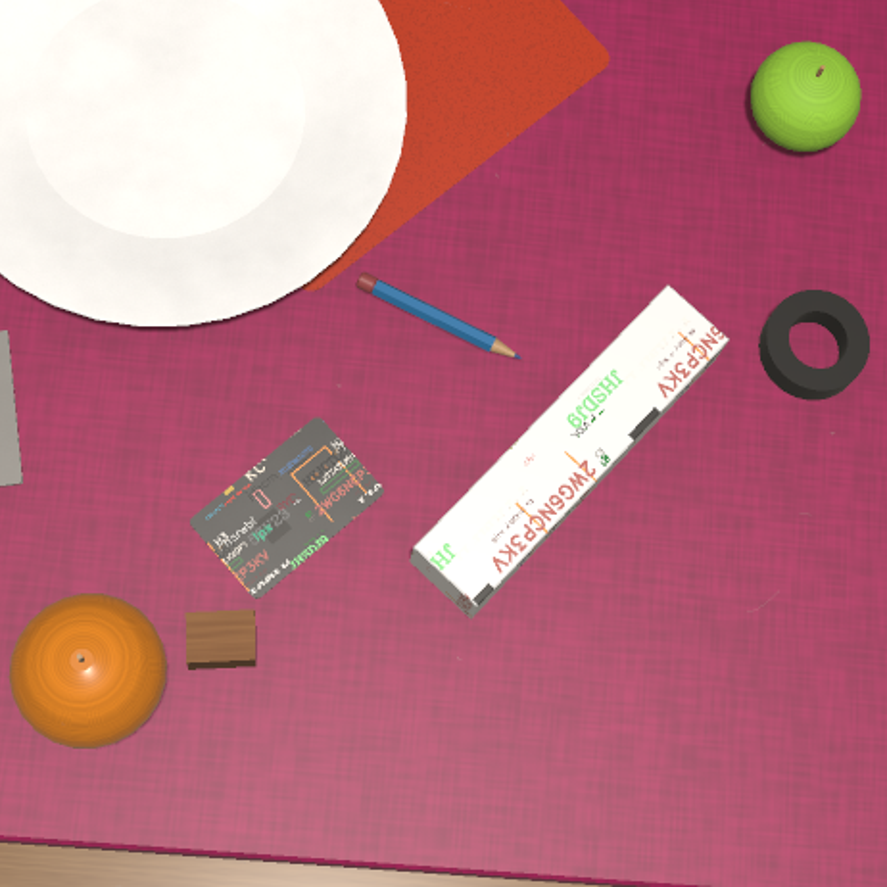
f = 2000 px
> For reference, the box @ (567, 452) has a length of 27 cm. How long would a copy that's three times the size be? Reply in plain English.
That would be 81 cm.
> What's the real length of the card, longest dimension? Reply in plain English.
It's 11.6 cm long.
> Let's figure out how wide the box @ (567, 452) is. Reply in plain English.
6 cm wide.
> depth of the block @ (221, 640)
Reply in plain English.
It's 133.1 cm away.
